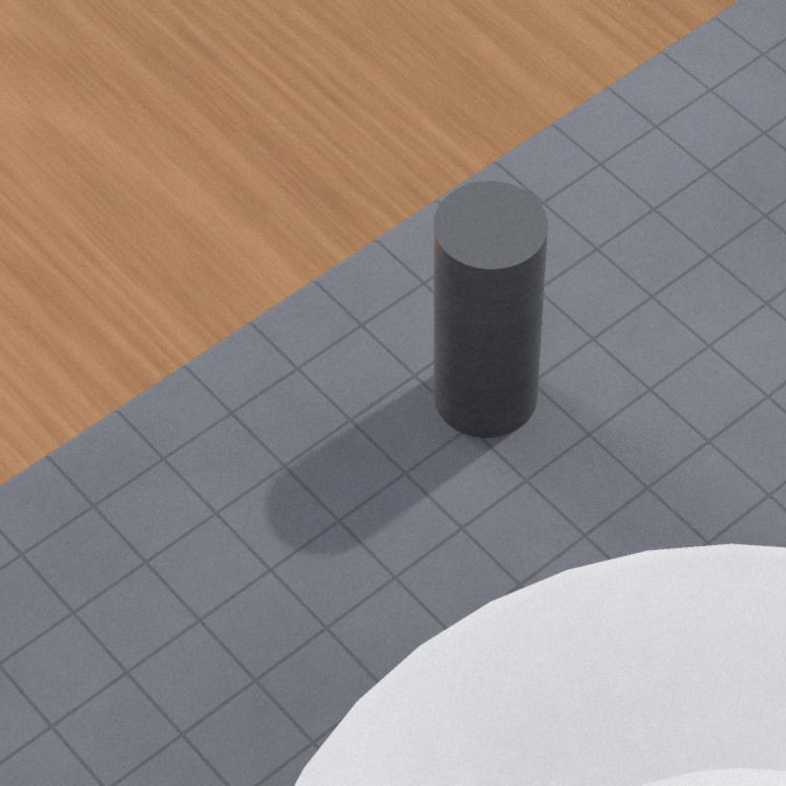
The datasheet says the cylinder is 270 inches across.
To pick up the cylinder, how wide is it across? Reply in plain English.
Roughly 0.9 inches. The 270 inches figure must have the wrong number or unit.
